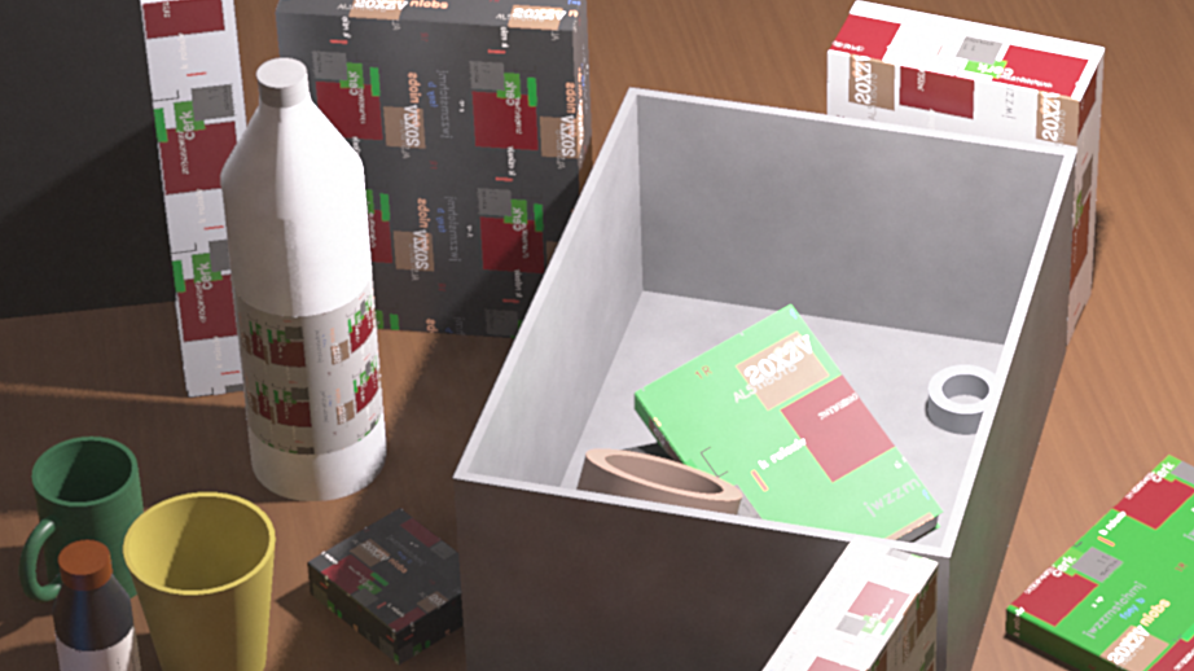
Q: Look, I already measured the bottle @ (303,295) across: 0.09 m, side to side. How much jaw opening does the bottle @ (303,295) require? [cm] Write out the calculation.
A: True span ≈ 9.0 cm (given)
No estimate is needed, so the answer is 9.0 cm.
